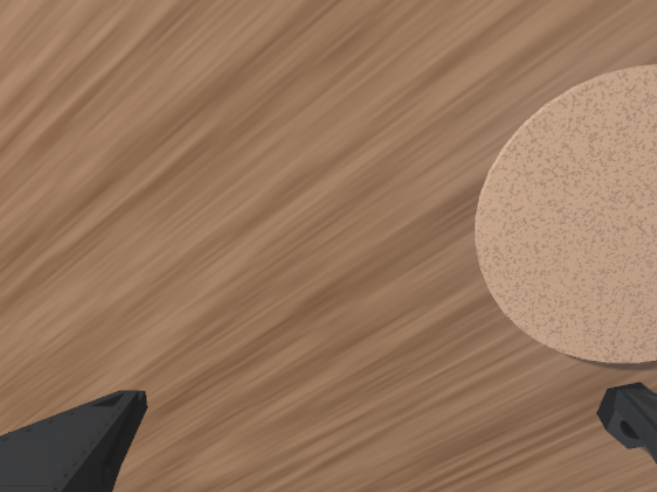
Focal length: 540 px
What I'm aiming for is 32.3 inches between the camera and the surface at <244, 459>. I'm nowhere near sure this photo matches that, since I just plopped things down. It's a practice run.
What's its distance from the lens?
9.2 inches
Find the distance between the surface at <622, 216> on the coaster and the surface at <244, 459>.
6.9 inches
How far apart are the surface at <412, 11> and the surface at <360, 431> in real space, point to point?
6.2 inches
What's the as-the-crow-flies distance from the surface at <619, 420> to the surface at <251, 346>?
5.3 inches
